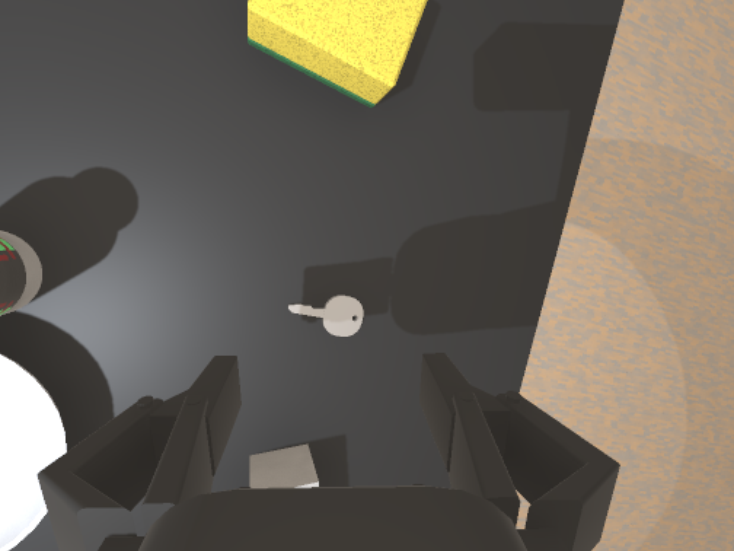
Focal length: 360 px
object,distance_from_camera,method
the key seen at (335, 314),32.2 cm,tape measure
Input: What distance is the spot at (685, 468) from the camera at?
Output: Seen from the camera, the spot at (685, 468) lies at a depth of 187.1 cm.
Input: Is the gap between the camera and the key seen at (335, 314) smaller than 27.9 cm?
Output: No
